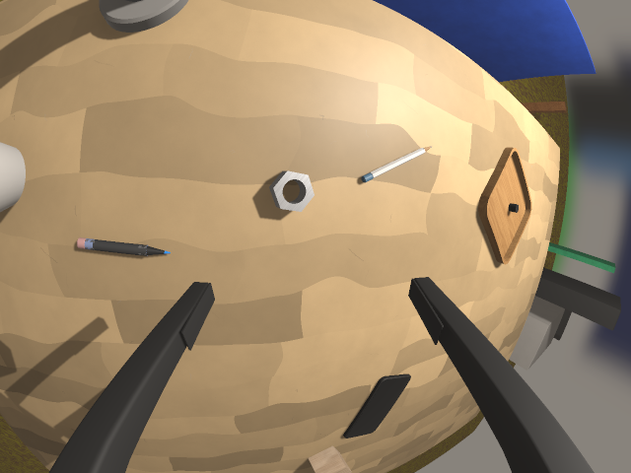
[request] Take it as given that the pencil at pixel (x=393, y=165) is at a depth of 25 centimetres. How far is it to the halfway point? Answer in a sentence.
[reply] Going by the figure you gave, it's 12.5 centimetres.
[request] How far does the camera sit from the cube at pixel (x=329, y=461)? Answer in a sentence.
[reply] The depth is 32.3 centimetres.
